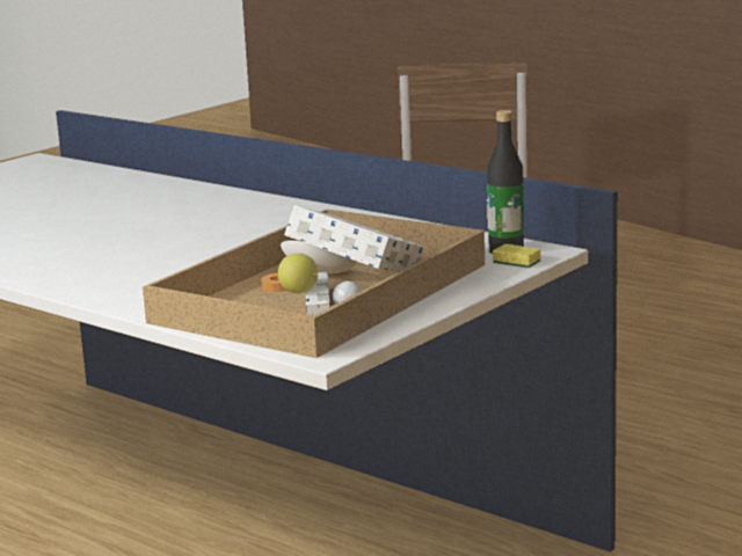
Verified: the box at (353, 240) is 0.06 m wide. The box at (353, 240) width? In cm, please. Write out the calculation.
Actual size = 6.0 cm (from the question)
No estimate is needed, so the answer is 6.0 cm.
